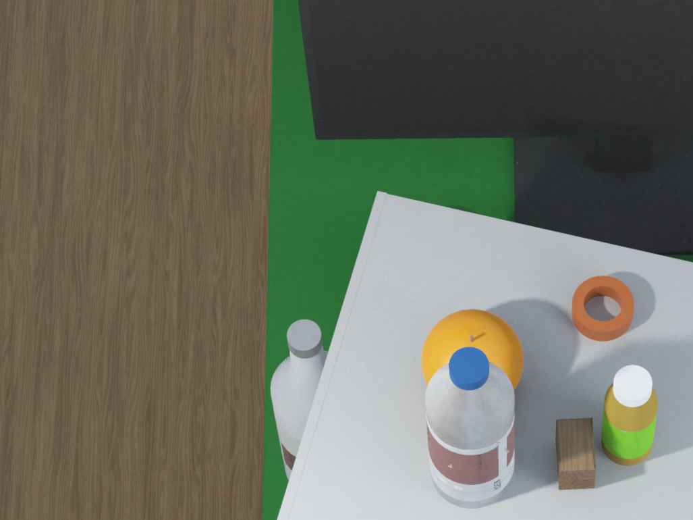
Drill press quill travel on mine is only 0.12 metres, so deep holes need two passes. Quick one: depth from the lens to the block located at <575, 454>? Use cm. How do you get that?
True span ~ 5.7 cm
Edge pixels: (573, 419), (577, 488)
Apparent span = sqrt((577 - 573)**2 + (488 - 419)**2) = 69 px
Focal length ~ 2810 px
Distance from the camera = focal length * true span / apparent span = 2810 * 5.7 / 69 = 232.1 cm
